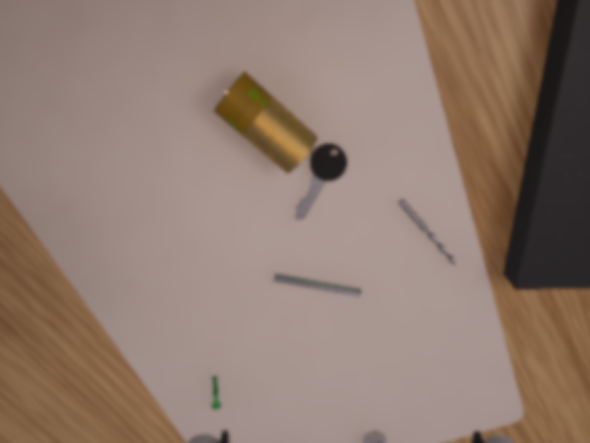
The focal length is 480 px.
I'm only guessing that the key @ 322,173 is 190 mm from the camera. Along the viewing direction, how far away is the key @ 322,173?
Approx. 275 mm.
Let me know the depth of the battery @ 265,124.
Approx. 243 mm.
